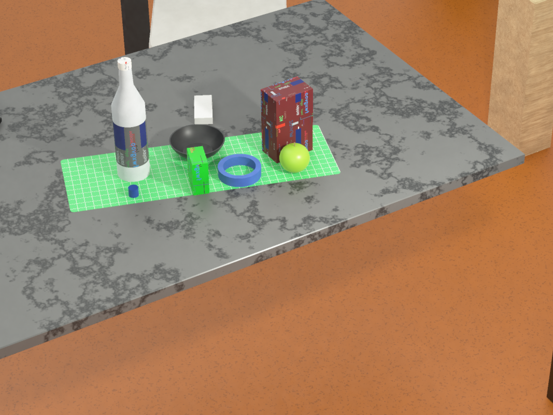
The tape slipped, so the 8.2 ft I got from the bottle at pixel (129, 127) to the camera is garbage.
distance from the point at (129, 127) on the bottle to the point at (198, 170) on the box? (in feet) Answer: 0.6 ft
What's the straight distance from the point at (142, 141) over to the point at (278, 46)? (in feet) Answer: 2.2 ft
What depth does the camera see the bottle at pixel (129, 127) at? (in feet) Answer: 10.6 ft
